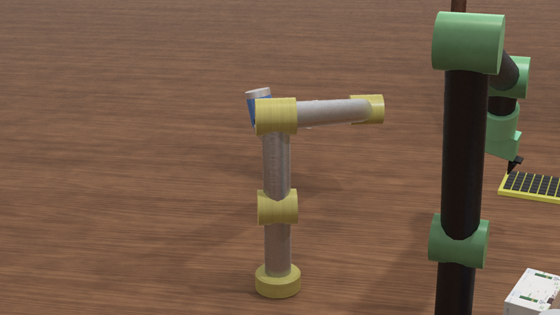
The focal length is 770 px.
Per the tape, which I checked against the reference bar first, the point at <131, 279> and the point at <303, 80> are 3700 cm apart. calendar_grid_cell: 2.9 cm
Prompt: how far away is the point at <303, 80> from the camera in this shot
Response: 266.3 cm

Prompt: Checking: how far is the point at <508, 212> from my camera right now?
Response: 165.5 cm

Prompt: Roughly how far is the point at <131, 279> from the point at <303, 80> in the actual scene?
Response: Roughly 139.4 cm. The 3700 cm figure must have the wrong number or unit.

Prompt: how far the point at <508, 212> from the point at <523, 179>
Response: 16.8 cm

